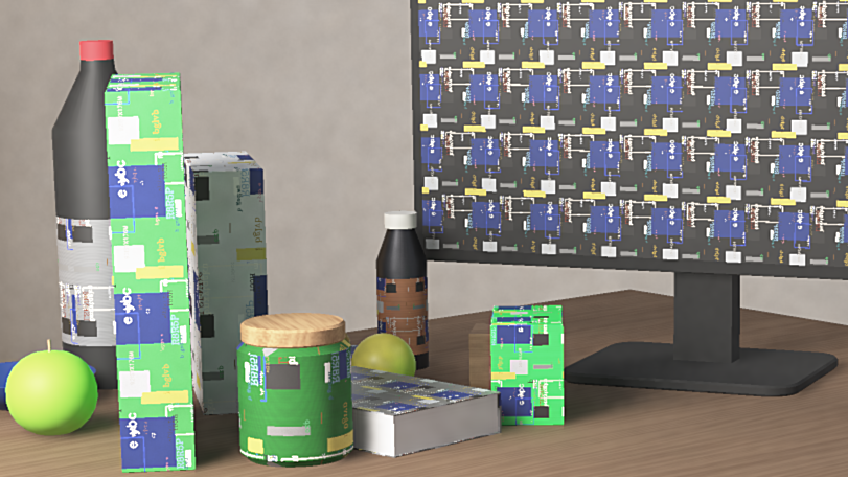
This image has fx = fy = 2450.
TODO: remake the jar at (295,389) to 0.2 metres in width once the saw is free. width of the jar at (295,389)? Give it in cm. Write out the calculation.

Distance ≈ 191.0 cm
Endpoints: (238, 391), (350, 388)
Apparent size = √((350 - 238)² + (391 - 388)²) = 112 px
True size = distance · apparent size / focal length = 191.0 · 112 / 2450 = 8.7 cm
